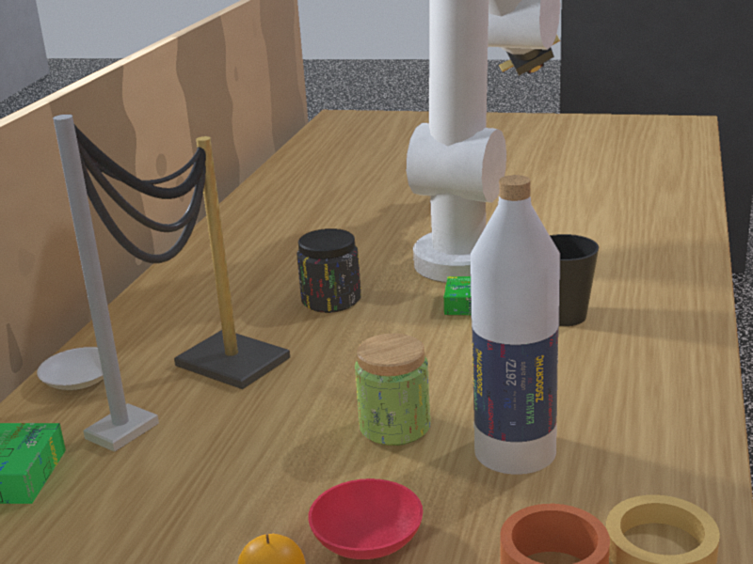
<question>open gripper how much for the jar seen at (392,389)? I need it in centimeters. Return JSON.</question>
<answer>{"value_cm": 7.8}</answer>
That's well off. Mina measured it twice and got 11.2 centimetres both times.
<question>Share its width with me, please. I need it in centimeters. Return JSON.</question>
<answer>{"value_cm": 11.2}</answer>
